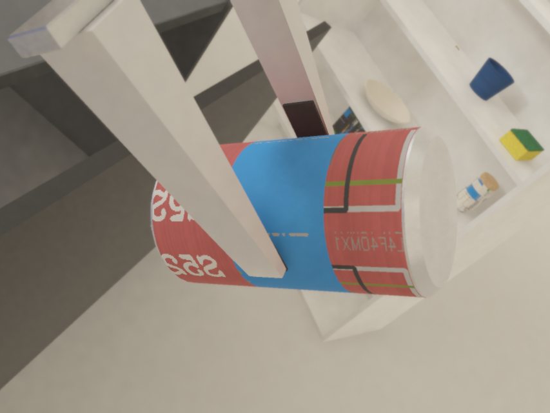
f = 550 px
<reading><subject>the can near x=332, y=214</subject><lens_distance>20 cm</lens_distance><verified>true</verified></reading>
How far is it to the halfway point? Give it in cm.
10 centimetres
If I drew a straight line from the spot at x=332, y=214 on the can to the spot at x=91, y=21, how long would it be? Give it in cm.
10.3 centimetres
